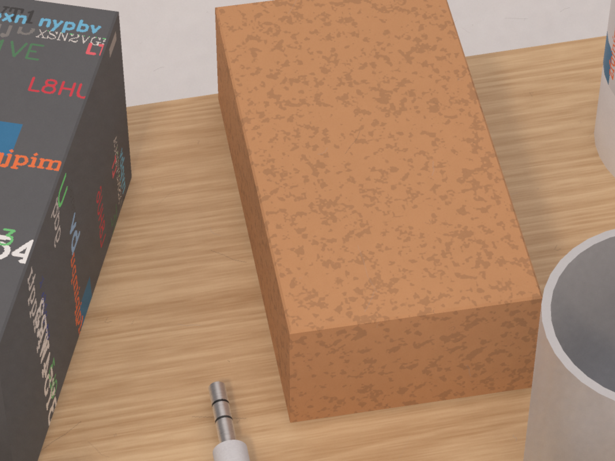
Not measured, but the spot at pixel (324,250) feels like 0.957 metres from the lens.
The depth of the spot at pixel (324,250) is 0.859 metres.
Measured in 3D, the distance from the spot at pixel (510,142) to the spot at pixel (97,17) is 0.185 metres.
